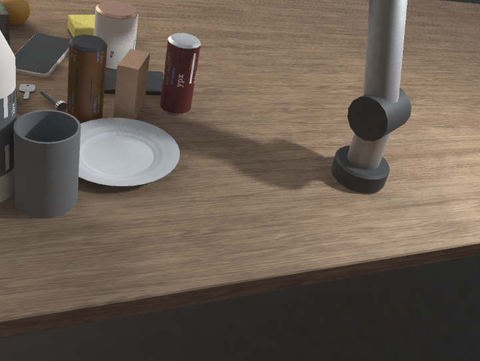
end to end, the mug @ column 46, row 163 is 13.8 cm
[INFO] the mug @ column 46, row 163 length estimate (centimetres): 13.8
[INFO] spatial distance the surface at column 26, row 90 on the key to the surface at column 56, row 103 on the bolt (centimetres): 7.8
